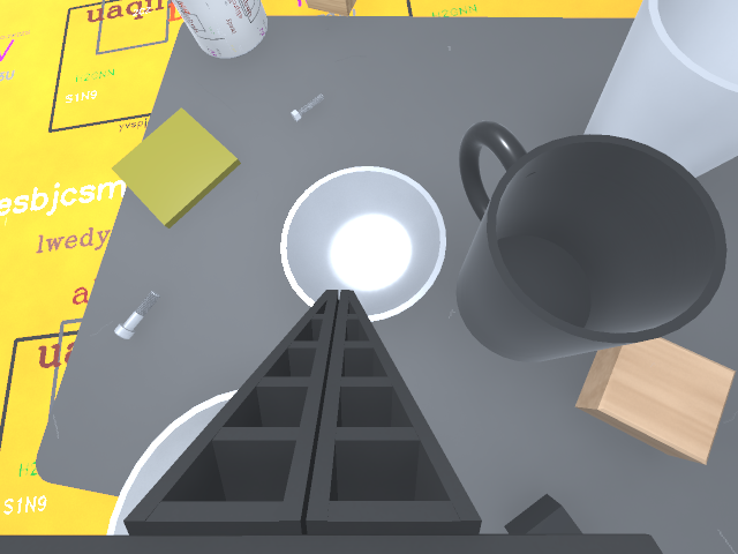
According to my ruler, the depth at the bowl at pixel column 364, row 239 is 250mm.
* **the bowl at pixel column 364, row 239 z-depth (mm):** 250
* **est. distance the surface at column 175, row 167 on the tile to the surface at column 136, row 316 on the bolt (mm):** 111
